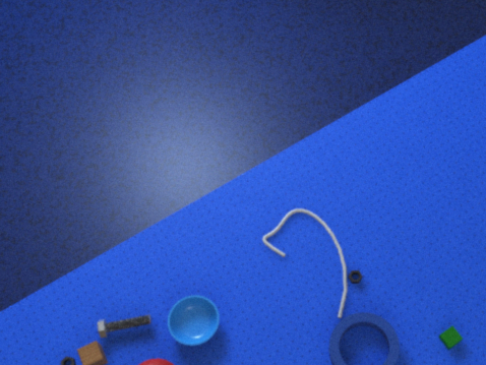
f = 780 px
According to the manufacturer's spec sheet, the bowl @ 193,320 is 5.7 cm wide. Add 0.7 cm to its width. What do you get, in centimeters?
6.4 cm
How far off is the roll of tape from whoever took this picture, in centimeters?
86.8 cm
